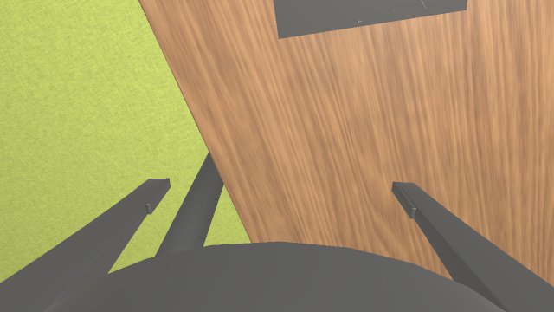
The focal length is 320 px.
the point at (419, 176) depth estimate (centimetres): 42.8
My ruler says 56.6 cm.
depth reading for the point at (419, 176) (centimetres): 56.6
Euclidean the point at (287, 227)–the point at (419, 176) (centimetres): 25.6
